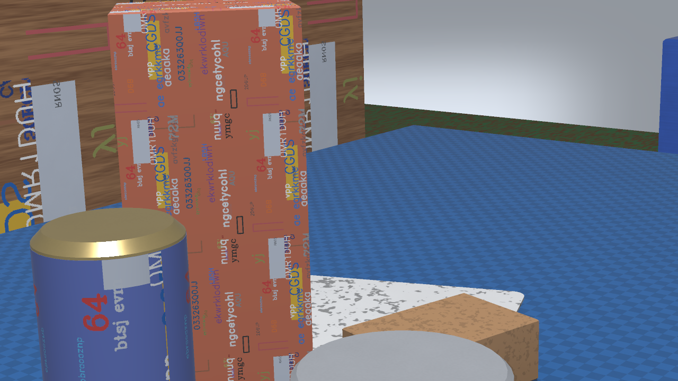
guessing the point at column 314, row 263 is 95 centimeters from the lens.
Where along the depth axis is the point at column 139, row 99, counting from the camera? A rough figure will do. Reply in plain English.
The camera is separated from the point at column 139, row 99 by 45 centimeters.
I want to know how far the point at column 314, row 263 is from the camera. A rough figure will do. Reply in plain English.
The camera is separated from the point at column 314, row 263 by 78 centimeters.
